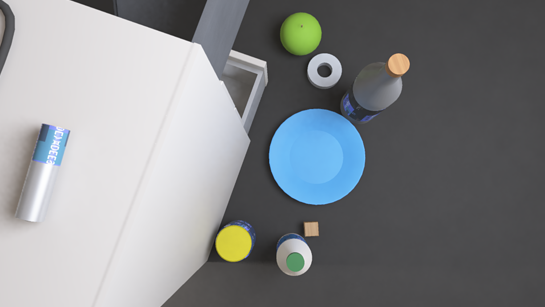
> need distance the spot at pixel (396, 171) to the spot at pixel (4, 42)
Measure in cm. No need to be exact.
74 centimetres.
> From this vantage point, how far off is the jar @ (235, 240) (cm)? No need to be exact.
76 centimetres.
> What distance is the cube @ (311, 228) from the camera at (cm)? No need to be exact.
85 centimetres.
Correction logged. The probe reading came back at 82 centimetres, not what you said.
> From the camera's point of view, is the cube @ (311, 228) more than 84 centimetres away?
Nope.
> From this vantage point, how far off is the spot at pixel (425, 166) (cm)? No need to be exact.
85 centimetres.
